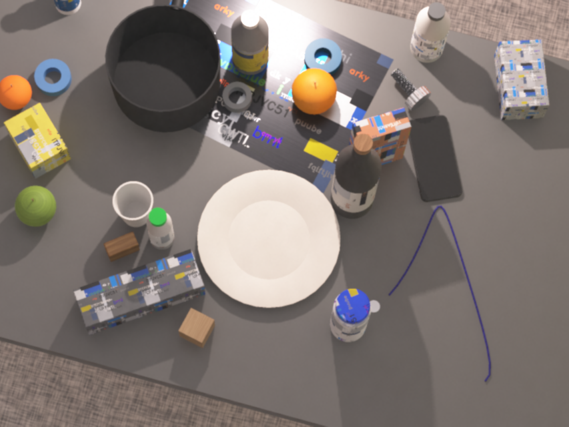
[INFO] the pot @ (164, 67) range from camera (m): 2.89
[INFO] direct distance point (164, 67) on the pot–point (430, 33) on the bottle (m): 0.48
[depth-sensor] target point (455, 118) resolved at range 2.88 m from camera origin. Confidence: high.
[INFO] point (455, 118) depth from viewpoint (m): 2.88
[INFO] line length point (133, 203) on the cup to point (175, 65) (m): 0.27
